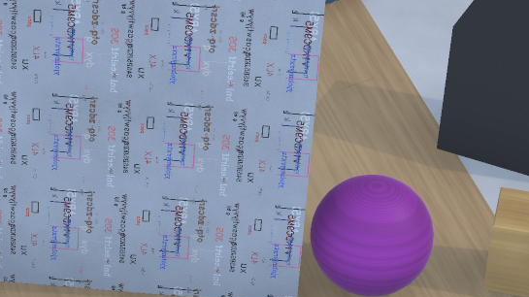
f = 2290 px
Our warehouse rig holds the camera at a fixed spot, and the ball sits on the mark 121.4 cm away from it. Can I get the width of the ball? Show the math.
Depth ~ 121.4 cm (as stated)
Opposite edges: (328, 278), (414, 192)
Apparent size = sqrt((414 - 328)**2 + (278 - 192)**2) = 122 px
Physical size = depth * apparent size / focal length = 121.4 * 122 / 2290 = 6.5 cm
